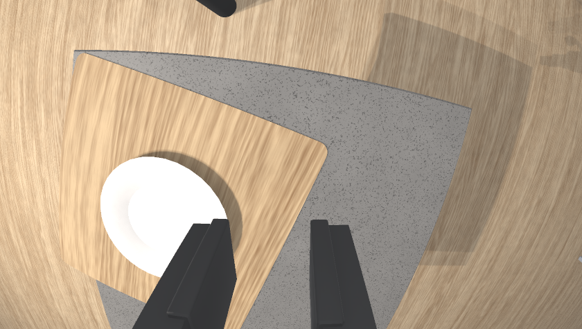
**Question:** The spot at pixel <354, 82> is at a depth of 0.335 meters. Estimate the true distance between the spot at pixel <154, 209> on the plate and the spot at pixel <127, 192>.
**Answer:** 0.047 meters

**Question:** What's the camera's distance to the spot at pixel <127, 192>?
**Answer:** 0.368 meters

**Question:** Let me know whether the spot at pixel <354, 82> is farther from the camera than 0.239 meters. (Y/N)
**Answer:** Y

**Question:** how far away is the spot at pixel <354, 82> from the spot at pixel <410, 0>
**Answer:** 0.99 meters

